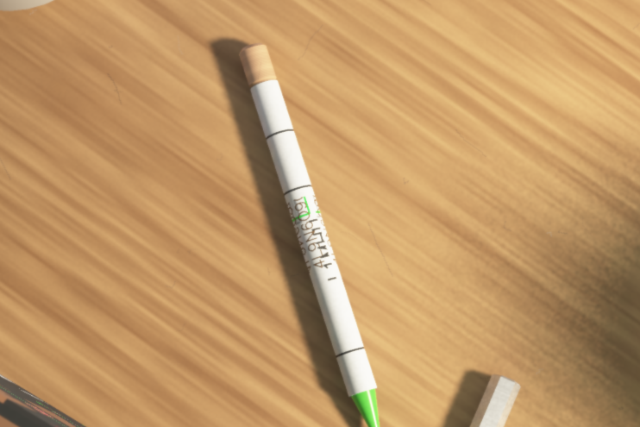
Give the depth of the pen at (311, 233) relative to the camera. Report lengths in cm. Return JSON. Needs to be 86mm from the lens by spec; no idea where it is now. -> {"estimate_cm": 46.6}
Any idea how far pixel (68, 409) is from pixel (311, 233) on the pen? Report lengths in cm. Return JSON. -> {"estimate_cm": 7.7}
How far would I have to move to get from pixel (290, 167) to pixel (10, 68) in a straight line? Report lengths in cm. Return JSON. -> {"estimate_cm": 8}
